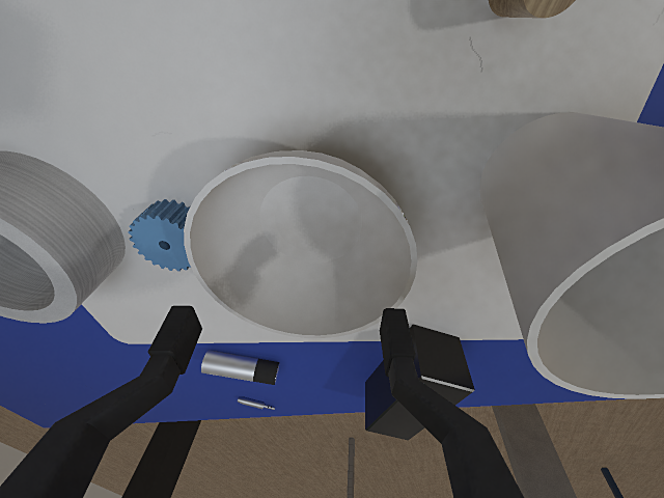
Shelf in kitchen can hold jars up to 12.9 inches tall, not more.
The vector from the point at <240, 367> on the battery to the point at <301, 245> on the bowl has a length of 6.1 inches.
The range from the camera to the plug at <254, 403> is 13.7 inches.
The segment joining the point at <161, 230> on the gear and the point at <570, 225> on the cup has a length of 7.8 inches.
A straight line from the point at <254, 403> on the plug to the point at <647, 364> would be 13.4 inches long.
